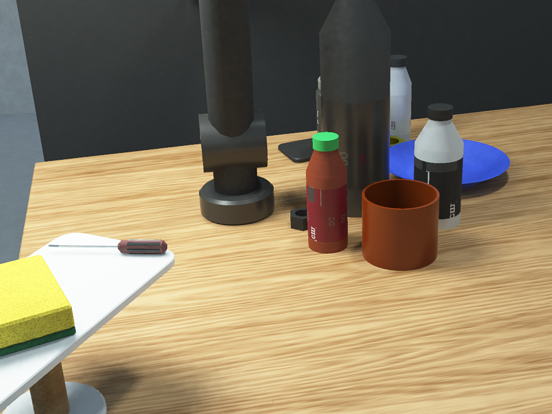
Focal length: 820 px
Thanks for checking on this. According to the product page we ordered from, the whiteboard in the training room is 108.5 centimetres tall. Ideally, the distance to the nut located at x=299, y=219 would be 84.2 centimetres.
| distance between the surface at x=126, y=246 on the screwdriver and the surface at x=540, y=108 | 94 centimetres |
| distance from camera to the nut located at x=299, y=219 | 103.4 centimetres |
